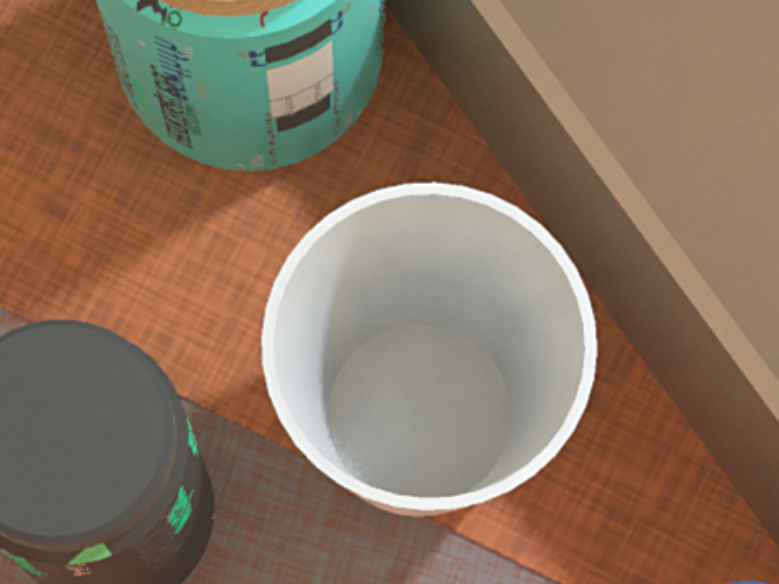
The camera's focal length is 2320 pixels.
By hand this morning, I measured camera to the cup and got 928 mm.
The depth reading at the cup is 928 mm.
